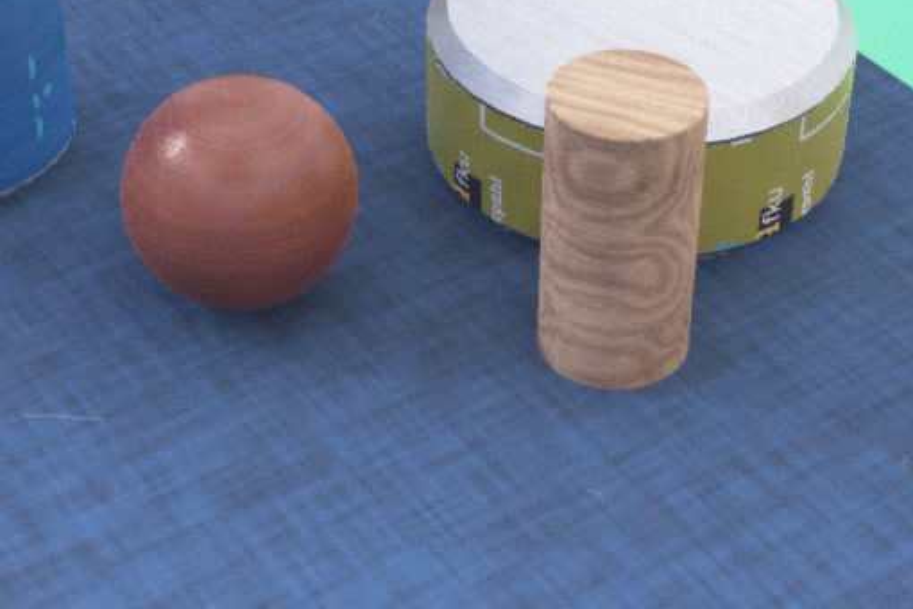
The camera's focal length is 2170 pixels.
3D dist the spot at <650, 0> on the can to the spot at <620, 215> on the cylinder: 3 inches
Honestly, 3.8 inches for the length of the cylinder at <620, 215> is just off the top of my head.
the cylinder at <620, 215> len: 2.4 inches
